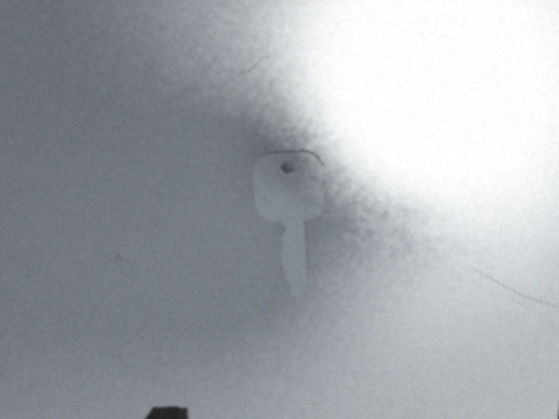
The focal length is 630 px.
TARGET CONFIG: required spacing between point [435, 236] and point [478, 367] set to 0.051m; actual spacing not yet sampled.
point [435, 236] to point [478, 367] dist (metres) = 0.049
